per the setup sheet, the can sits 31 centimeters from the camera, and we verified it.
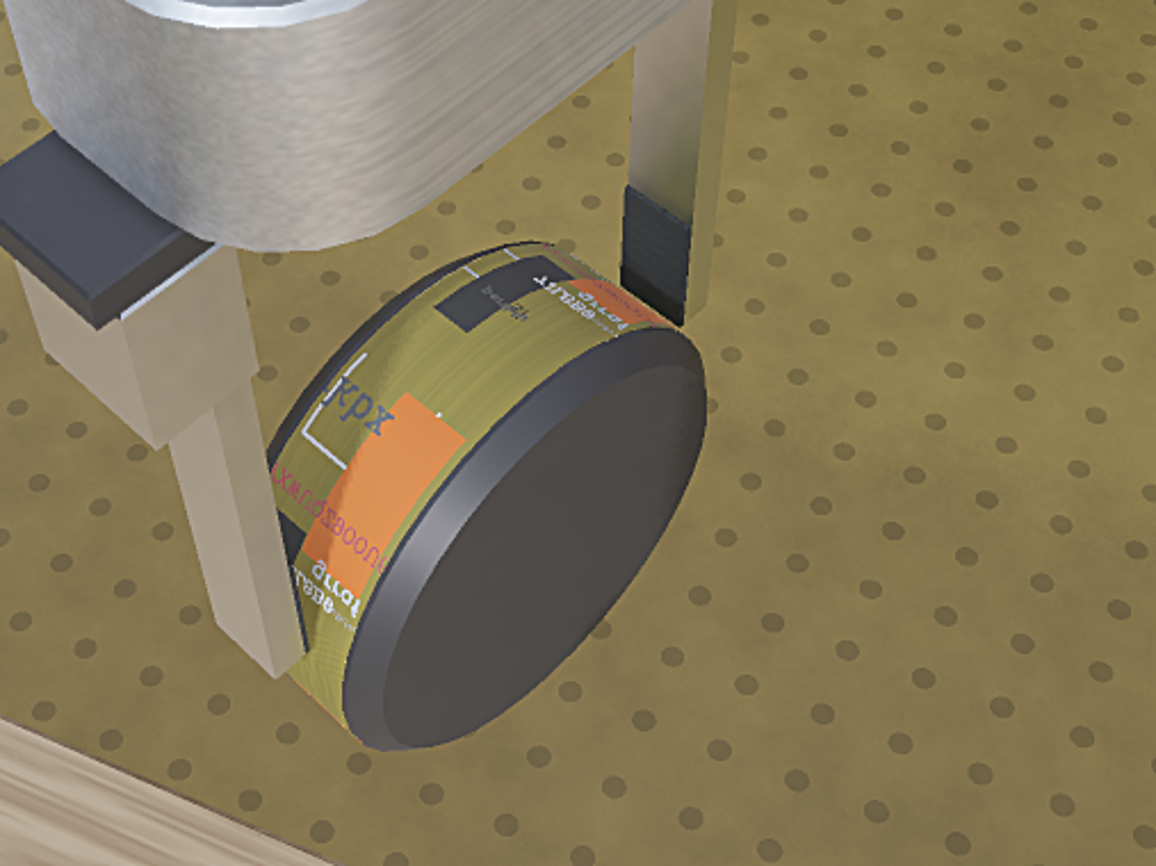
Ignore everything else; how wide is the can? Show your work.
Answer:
Depth ~ 31.0 cm (your figure)
Opposite edges: (304, 686), (626, 293)
Size in the image = sqrt((626 - 304)**2 + (686 - 293)**2) = 508 px
Focal length ~ 1970 px
True size = depth * size in the image / focal length = 31.0 * 508 / 1970 = 8.0 cm
